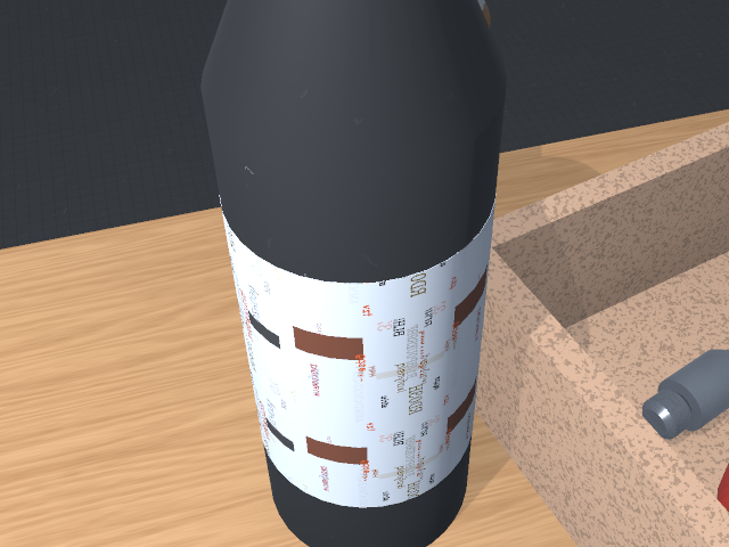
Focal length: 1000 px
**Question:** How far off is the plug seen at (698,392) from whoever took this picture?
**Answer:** Approx. 37.6 centimeters

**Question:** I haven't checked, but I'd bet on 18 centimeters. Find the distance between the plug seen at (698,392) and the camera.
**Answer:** Approx. 37.6 centimeters

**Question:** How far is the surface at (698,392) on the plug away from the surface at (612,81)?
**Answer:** Approx. 180.8 centimeters

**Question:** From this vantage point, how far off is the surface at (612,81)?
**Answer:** Approx. 208.3 centimeters

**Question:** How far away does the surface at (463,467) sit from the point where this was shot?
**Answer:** Approx. 35 centimeters

